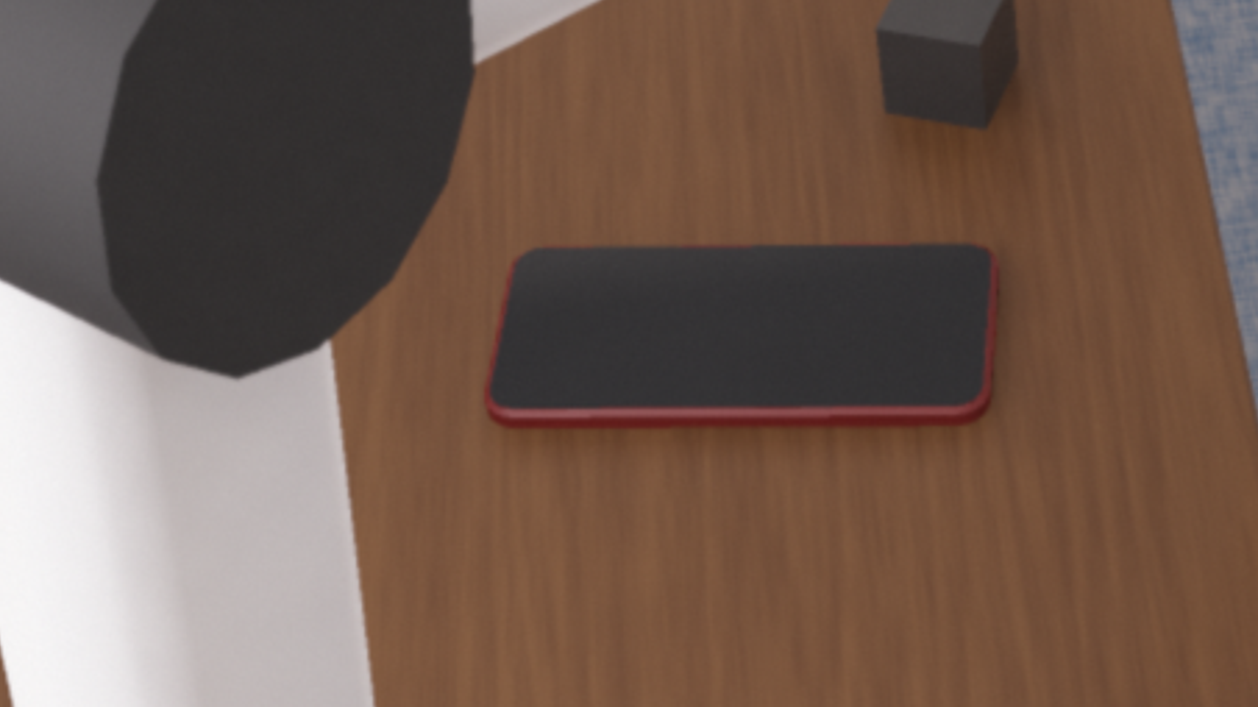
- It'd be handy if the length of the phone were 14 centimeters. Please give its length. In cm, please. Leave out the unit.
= 15.3
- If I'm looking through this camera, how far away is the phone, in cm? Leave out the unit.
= 100
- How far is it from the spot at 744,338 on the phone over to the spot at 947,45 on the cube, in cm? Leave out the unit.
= 12.4
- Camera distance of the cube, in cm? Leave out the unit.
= 104.5
